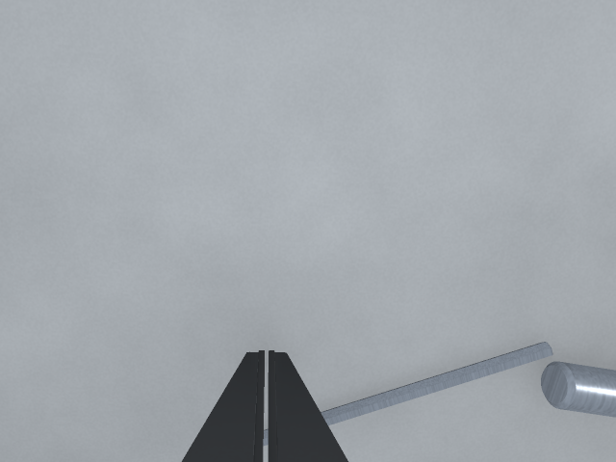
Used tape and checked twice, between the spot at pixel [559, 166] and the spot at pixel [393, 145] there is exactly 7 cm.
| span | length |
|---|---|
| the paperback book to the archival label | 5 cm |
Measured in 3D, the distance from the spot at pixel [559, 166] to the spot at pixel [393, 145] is 7 cm.
